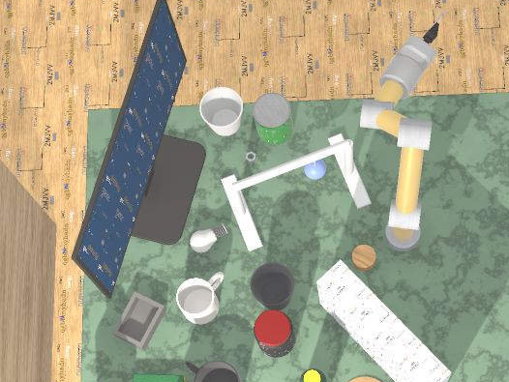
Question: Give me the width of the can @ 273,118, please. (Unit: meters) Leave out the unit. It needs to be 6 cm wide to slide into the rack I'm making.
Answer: 0.07

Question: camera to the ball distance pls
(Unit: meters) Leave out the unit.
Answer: 2.44

